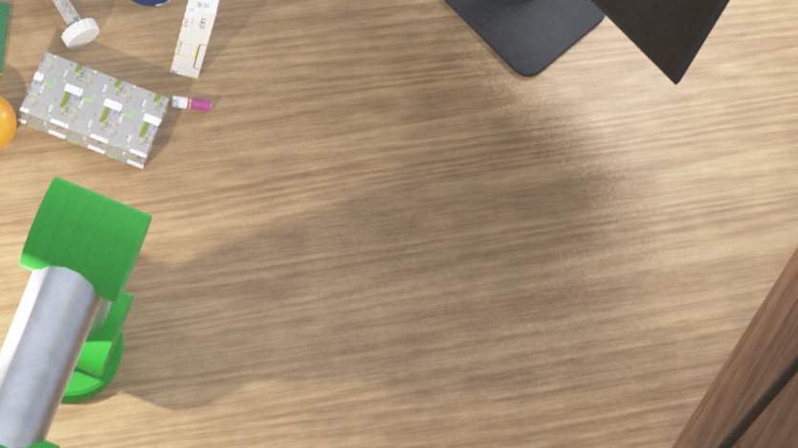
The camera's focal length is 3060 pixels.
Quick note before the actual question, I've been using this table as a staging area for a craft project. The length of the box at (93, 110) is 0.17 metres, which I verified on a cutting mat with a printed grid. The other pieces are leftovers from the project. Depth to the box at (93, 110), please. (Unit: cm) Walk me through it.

Real size ~ 17.0 cm (from the question)
Endpoints: (31, 86), (156, 134)
Size in pixels = sqrt((156 - 31)**2 + (134 - 86)**2) = 134 px
Distance = focal length * real size / size in pixels = 3060 * 17.0 / 134 = 388.2 cm
